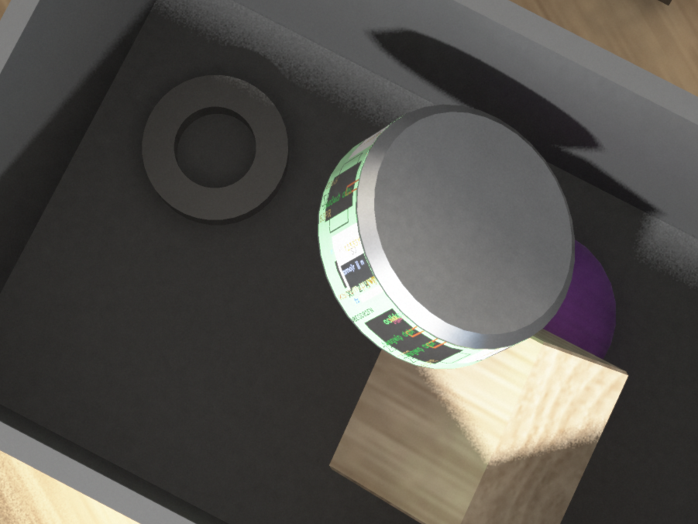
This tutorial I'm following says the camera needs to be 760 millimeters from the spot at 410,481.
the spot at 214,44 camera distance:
1087 millimeters
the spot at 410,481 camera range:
954 millimeters
